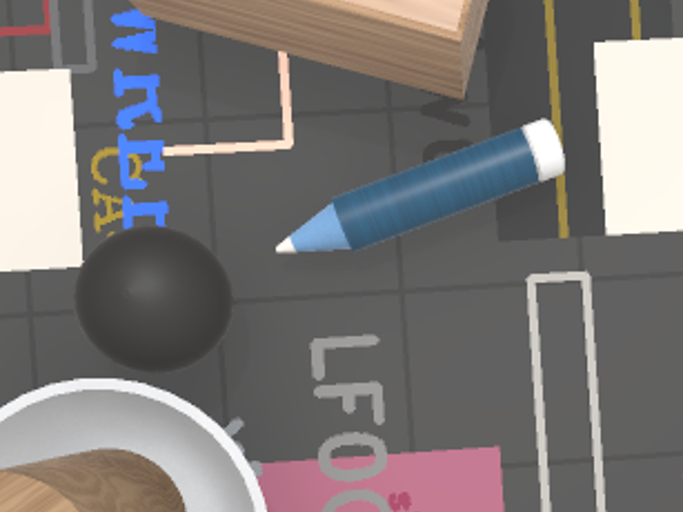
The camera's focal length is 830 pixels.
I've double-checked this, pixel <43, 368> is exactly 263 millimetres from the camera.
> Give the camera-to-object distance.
That's 263 millimetres.
